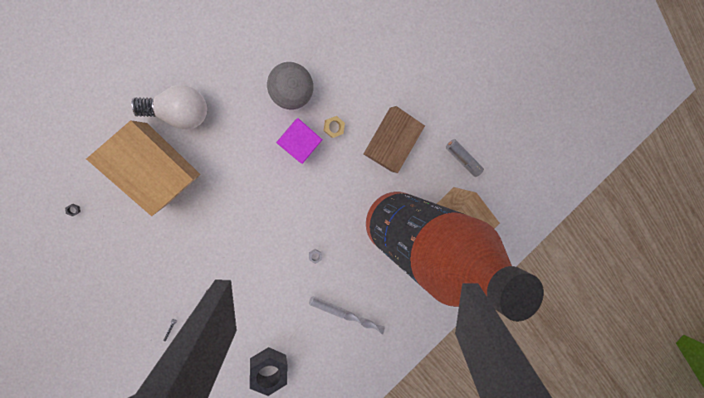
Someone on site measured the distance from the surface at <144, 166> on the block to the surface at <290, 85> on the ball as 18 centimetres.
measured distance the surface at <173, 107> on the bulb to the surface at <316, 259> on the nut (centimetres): 26.1
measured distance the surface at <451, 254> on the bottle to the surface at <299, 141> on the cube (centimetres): 22.7
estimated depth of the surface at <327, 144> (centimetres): 49.4
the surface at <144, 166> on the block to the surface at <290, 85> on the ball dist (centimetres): 18
